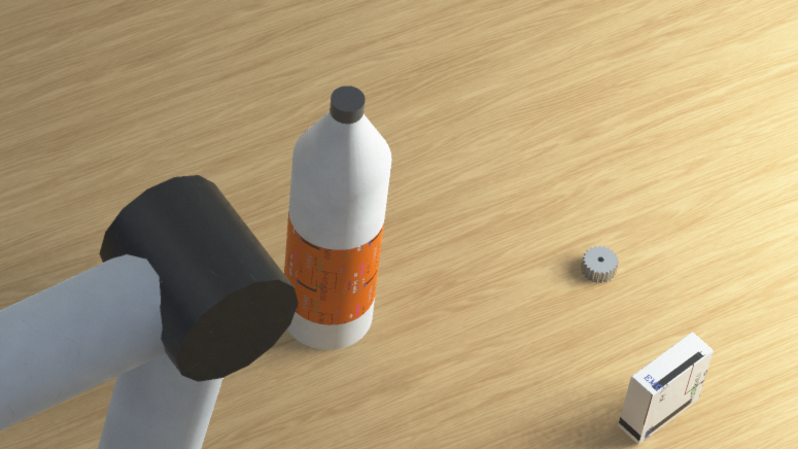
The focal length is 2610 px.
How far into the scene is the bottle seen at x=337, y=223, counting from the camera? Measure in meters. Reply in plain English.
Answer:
The distance between the lens and the bottle seen at x=337, y=223 is 2.33 m.
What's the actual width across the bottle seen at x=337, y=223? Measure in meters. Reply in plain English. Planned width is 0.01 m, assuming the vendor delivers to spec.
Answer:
Width-wise, the bottle seen at x=337, y=223 comes in at 0.09 m.
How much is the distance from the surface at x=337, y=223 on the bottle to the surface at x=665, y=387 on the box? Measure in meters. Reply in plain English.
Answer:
Straight-line distance, the surface at x=337, y=223 on the bottle to the surface at x=665, y=387 on the box: 0.34 m.
